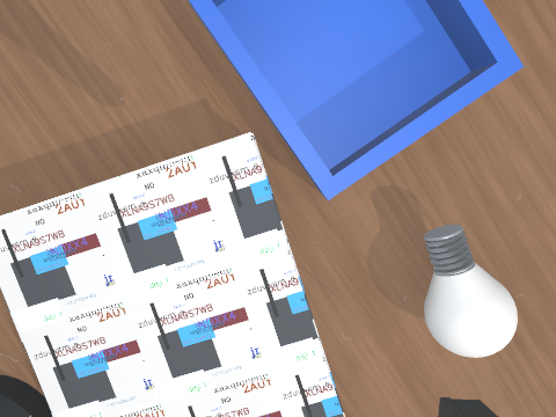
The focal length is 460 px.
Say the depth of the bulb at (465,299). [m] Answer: Roughly 0.19 m from the viewpoint.
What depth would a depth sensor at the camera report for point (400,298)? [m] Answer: Estimated at 0.223 m.
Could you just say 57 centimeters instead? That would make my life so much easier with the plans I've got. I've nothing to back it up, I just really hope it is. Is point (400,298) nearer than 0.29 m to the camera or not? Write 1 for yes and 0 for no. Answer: 1
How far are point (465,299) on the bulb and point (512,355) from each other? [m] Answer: Close to 0.062 m.
